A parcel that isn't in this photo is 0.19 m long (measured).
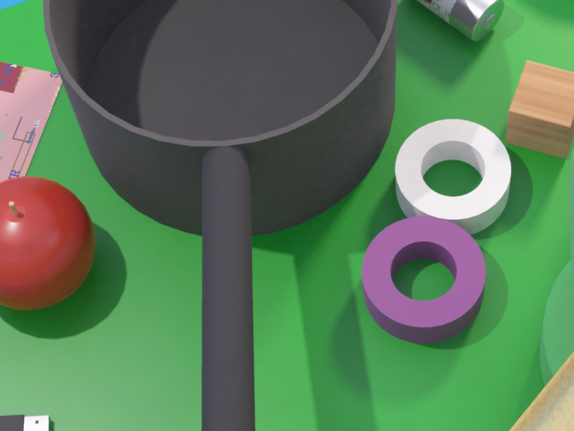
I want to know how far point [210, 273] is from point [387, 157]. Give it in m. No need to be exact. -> approx 0.17 m
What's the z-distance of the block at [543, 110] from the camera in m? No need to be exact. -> I'd estimate 0.87 m.
